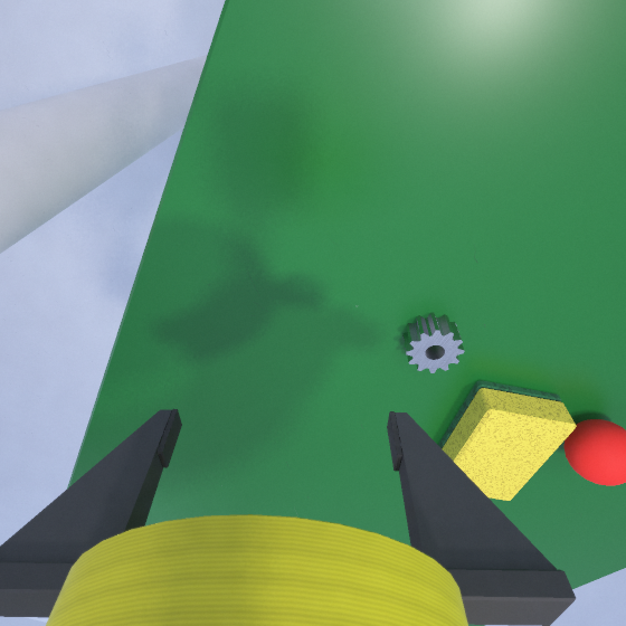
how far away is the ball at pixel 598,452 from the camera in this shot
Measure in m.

Around 0.262 metres

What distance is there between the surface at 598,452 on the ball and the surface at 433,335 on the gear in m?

Around 0.14 metres

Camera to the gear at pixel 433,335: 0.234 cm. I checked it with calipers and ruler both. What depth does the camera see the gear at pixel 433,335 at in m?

Roughly 0.234 metres. The 0.234 cm figure must have the wrong number or unit.

